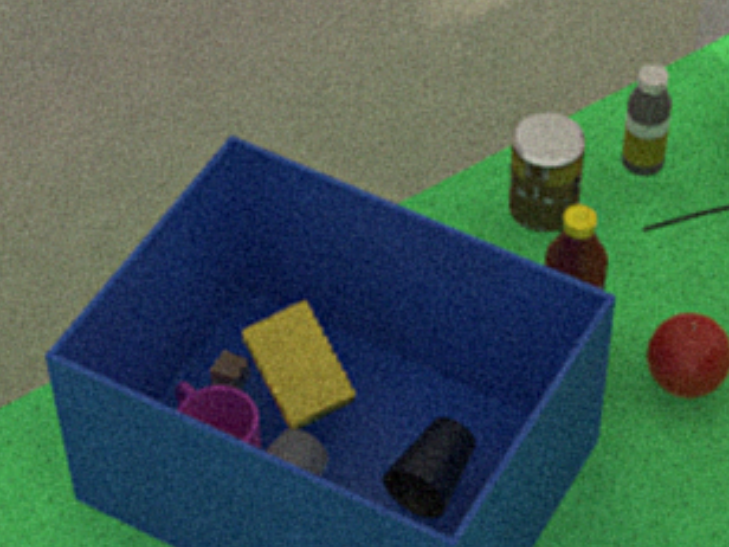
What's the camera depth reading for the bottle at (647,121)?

221cm.

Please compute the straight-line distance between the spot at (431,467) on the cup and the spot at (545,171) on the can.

36cm.

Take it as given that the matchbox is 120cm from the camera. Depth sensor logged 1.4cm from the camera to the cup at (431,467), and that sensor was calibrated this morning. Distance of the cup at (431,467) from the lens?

That 1.4cm doesn't fit this picture. I'd estimate 196cm.

